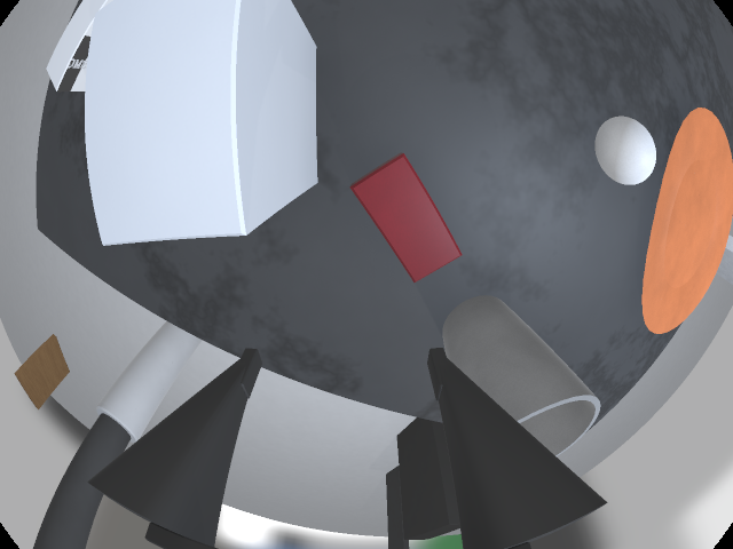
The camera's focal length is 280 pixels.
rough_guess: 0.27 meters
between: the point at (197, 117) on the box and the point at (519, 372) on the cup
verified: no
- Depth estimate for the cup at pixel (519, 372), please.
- It's about 0.098 meters away.
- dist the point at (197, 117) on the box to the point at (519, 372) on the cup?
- roughly 0.135 meters
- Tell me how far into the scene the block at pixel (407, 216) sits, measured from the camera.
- Approximately 0.13 meters.
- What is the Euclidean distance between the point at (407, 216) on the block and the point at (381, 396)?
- 0.151 meters
